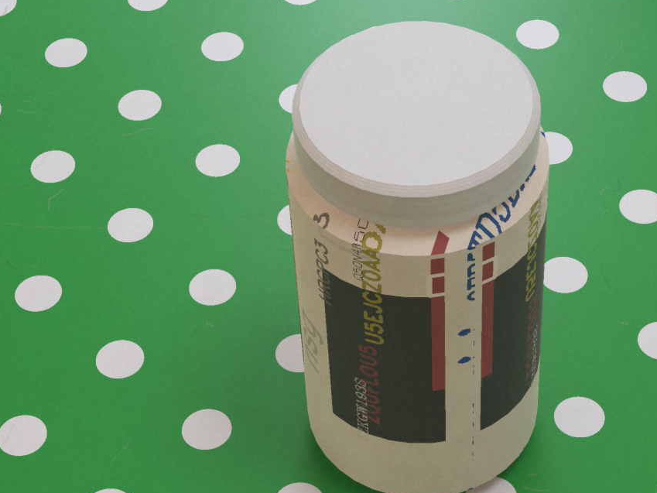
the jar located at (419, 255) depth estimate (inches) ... 19.5
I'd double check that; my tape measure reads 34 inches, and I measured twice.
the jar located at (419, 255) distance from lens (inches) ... 34
